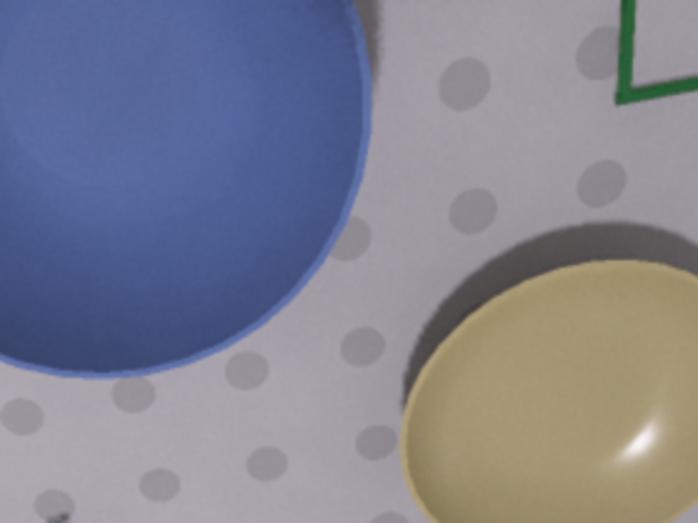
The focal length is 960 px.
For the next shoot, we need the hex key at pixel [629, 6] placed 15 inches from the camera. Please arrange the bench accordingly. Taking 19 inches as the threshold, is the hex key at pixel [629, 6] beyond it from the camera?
No
